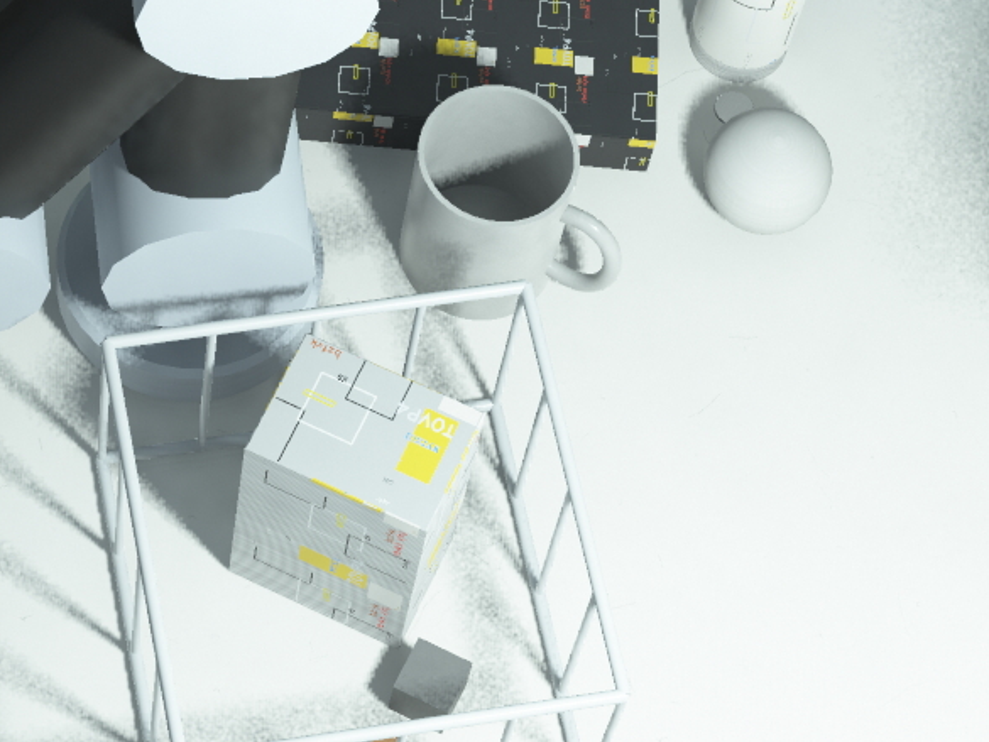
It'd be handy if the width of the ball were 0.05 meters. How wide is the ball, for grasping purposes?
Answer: Around 0.07 meters, I'd say.
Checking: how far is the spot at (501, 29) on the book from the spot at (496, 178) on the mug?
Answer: About 0.08 meters.
